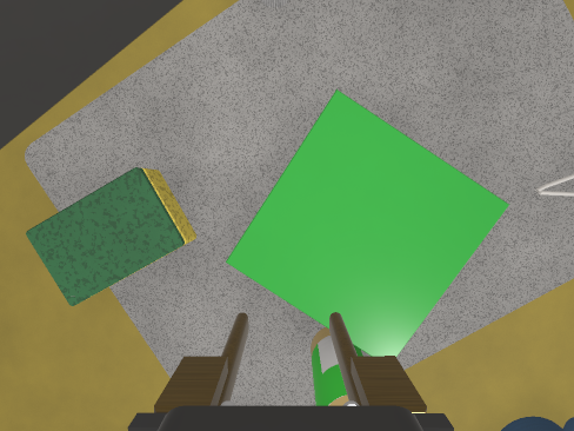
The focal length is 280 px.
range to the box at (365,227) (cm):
19.6
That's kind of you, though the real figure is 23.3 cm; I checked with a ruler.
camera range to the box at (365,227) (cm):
23.3
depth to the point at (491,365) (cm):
28.5
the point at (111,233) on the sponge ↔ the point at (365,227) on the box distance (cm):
21.3
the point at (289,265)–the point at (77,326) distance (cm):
23.6
